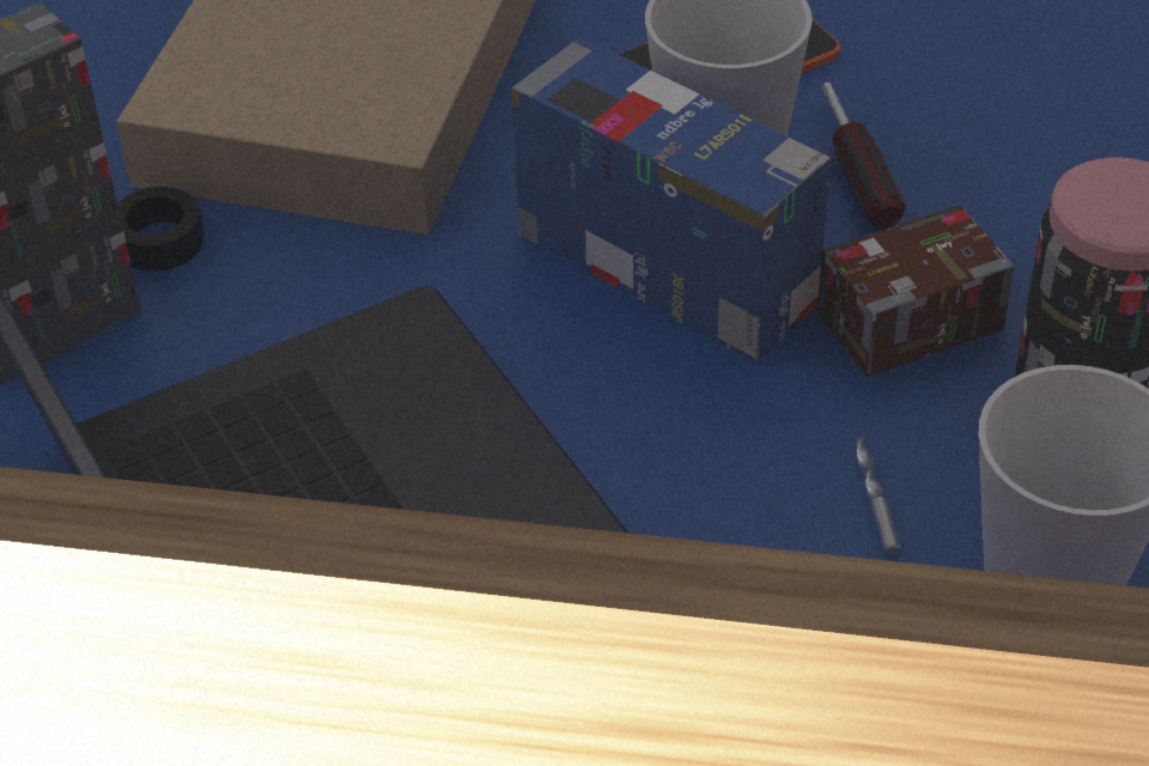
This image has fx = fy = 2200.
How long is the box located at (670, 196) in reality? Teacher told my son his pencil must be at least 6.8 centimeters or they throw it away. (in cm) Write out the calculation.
Depth ≈ 116.8 cm
Edge pixels: (513, 121), (818, 273)
Size in pixels = √((818 − 513)² + (273 − 121)²) = 341 px
Real size = depth × size in pixels / focal length = 116.8 × 341 / 2200 = 18.1 cm
